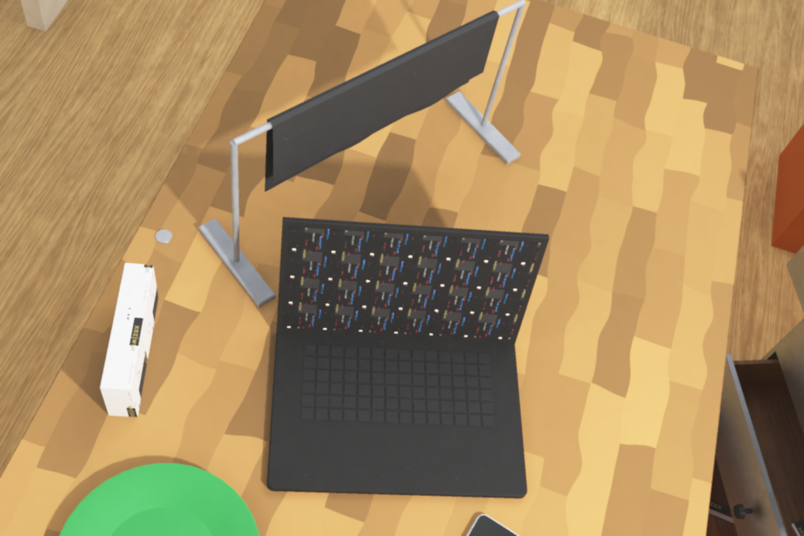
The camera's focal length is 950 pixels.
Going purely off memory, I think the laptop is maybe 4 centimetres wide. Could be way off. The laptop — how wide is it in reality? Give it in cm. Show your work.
Distance from the camera ~ 132.6 cm
Edges: (275, 353), (516, 368)
Size in pixels = sqrt((516 - 275)**2 + (368 - 353)**2) = 241 px
Real size = distance from the camera * size in pixels / focal length = 132.6 * 241 / 950 = 33.6 cm
